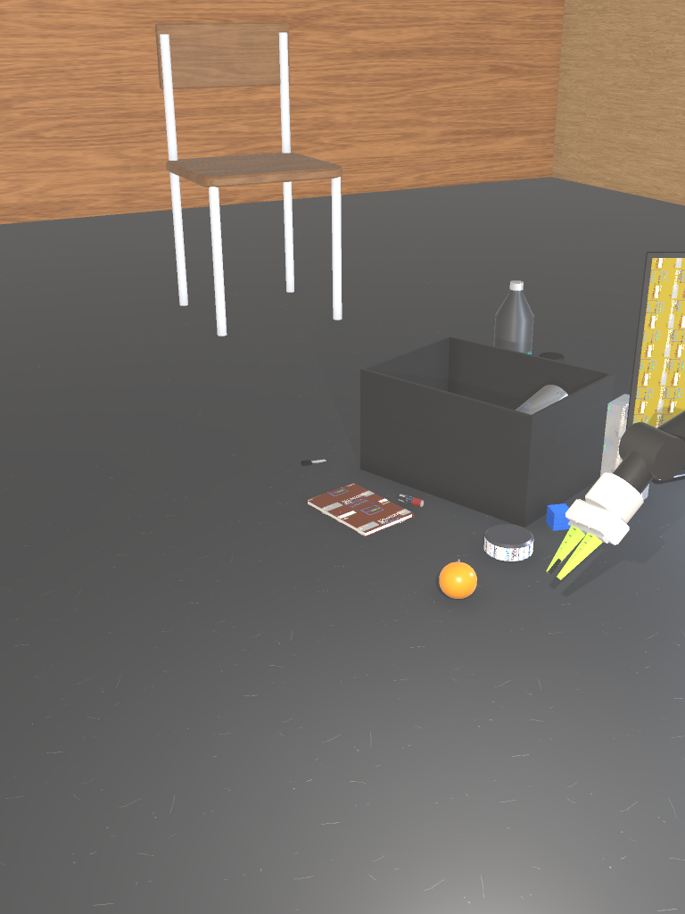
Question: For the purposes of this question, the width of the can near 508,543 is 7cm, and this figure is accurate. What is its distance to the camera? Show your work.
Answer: Real size ≈ 7.0 cm (your figure)
Edge pixels: (484, 543), (532, 543)
Size in pixels = 532 − 484 = 48 px
Focal length ≈ 1000 px
Depth = focal length × real size / size in pixels = 1000 × 7.0 / 48 = 145.8 cm
